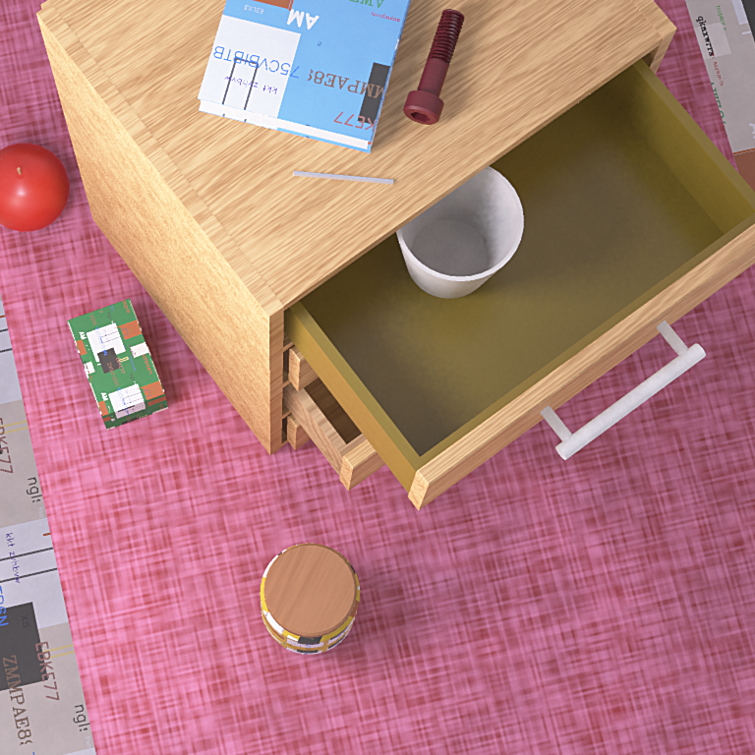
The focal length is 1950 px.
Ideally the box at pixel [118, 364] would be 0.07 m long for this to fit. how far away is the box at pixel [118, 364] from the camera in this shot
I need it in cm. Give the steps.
Real size ~ 9.9 cm
Opposite edges: (98, 309), (138, 419)
Apparent size = sqrt((138 - 98)**2 + (419 - 309)**2) = 117 px
Depth = focal length * real size / apparent size = 1950 * 9.9 / 117 = 165.0 cm
